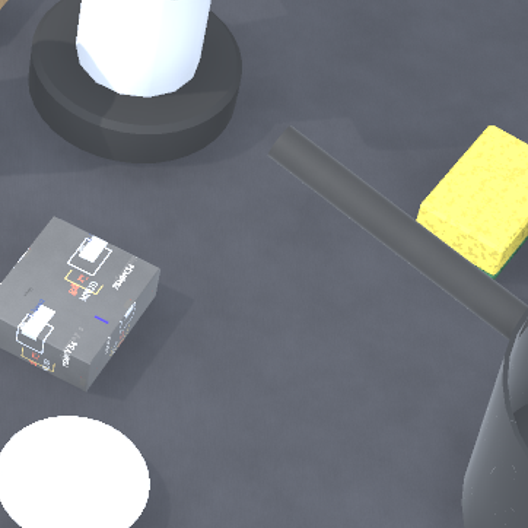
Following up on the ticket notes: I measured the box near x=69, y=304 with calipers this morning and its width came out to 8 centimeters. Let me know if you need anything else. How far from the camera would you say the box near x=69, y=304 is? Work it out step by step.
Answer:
True size: about 8.0 cm (as stated)
Endpoints: (11, 272), (128, 332)
Size in the image = sqrt((128 - 11)^2 + (332 - 272)^2) = 131 px
Focal length: about 2370 px
Depth = focal length * true size / size in the image = 2370 * 8.0 / 131 = 144.7 cm
